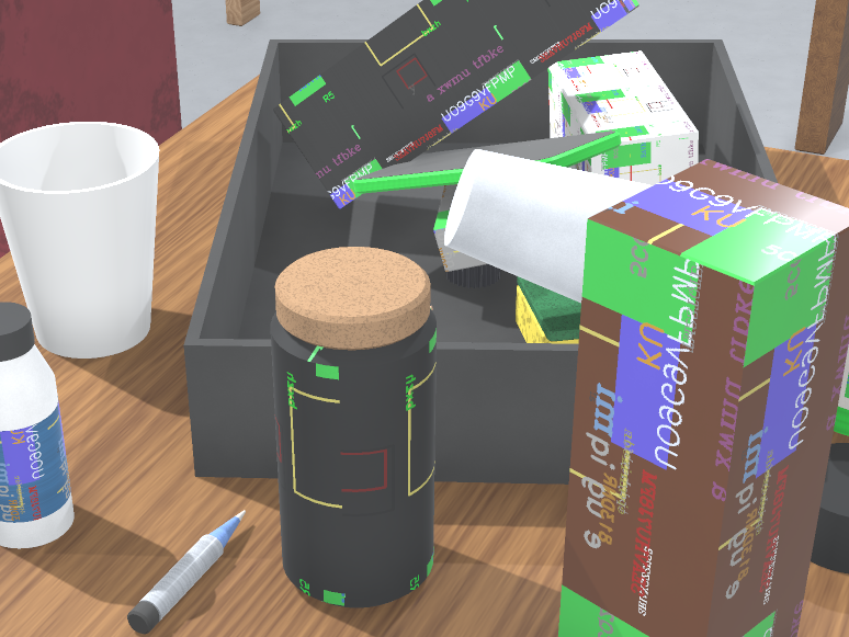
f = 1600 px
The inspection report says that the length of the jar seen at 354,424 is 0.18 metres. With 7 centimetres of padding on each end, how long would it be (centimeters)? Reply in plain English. That would be 32 centimetres.
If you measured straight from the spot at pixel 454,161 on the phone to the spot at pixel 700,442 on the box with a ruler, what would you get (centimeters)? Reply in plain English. I get 44.1 centimetres.
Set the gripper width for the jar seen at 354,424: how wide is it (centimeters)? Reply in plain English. 7.7 centimetres wide.
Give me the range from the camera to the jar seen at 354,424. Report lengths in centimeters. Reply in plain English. The depth is 74.2 centimetres.
